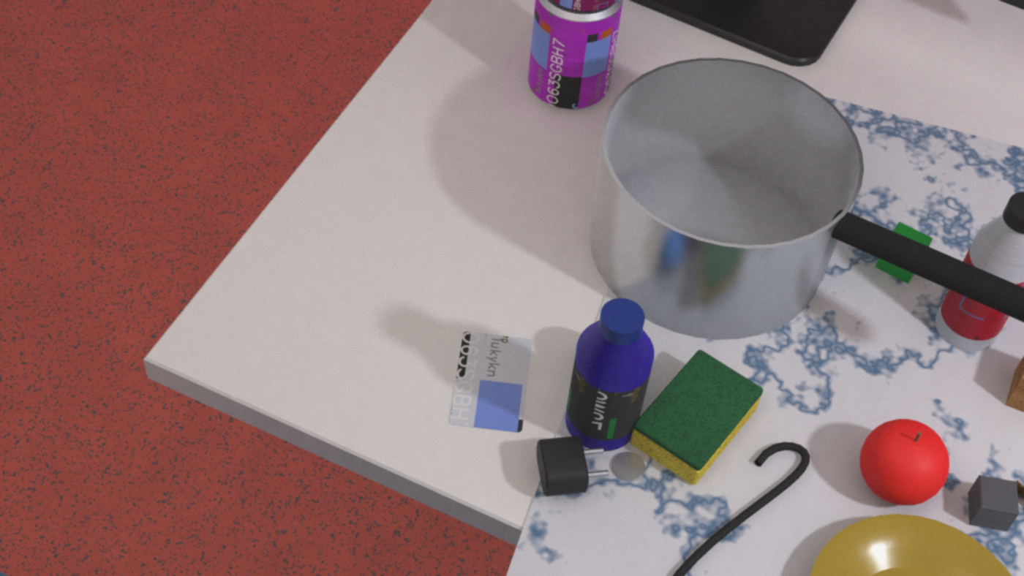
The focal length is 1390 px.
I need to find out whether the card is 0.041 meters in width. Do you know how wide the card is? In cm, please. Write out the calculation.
Distance from the camera: about 105.0 cm
Edge pixels: (457, 377), (526, 386)
Span in the image = sqrt((526 - 457)^2 + (386 - 377)^2) = 70 px
Real span = distance from the camera * span in the image / focal length = 105.0 * 70 / 1390 = 5.3 cm
